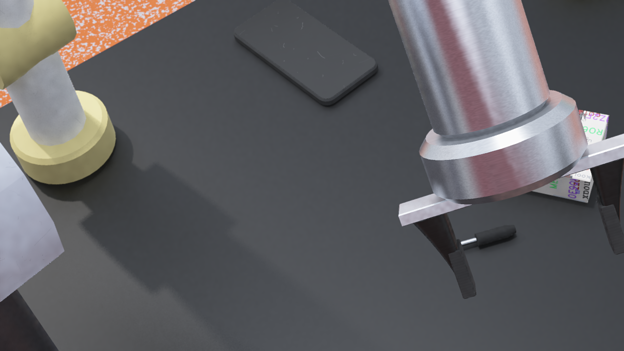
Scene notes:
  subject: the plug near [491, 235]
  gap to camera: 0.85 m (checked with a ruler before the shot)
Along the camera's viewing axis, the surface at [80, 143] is 0.94 m out.
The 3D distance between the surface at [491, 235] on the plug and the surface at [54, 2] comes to 0.4 m.
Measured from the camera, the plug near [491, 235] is 0.85 m away.
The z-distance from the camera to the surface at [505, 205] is 0.88 m.
